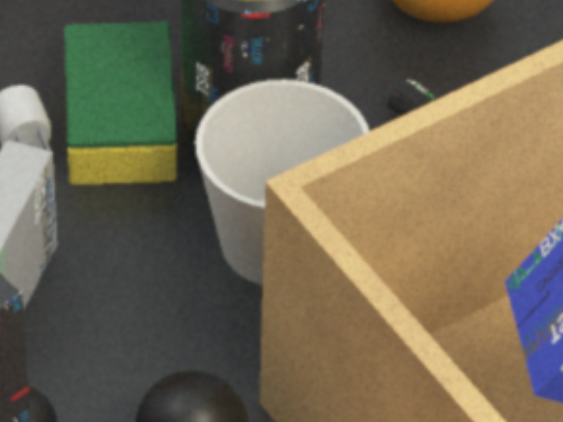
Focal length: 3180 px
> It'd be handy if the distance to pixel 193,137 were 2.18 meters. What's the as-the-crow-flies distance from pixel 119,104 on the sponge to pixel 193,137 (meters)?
They're about 0.05 meters apart.
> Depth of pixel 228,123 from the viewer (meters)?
I'd say 1.67 meters.
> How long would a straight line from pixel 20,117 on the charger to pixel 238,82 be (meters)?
My estimate is 0.12 meters.
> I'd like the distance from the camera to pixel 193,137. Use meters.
Depth: 1.73 meters.
